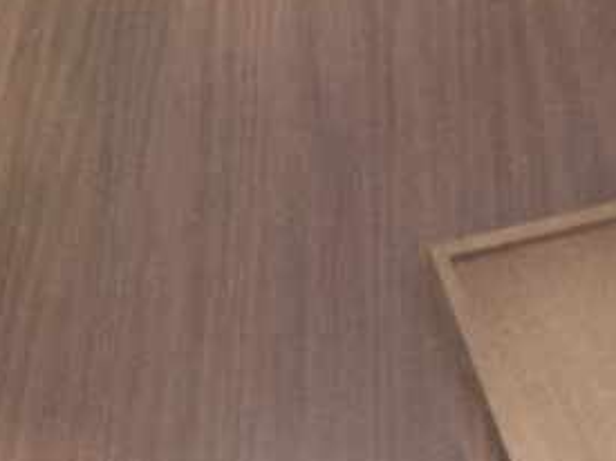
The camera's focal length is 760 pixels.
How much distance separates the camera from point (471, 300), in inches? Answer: About 8.5 inches.
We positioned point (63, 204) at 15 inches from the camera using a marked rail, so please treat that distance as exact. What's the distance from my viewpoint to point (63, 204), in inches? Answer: 15 inches.
